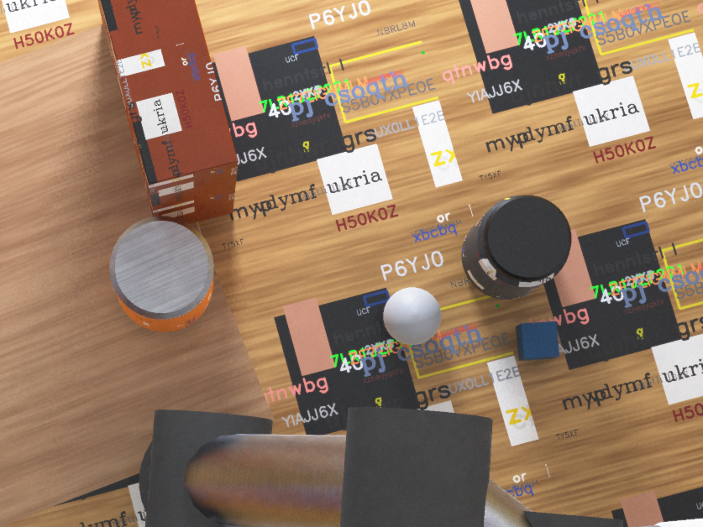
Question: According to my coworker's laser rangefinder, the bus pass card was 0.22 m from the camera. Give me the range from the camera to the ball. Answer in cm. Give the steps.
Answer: Physical span ≈ 4.1 cm
Endpoints: (392, 296), (432, 335)
Apparent span = √((432 − 392)² + (335 − 296)²) = 56 px
Focal length ≈ 1960 px
Distance from the camera = focal length × physical span / apparent span = 1960 × 4.1 / 56 = 143.5 cm
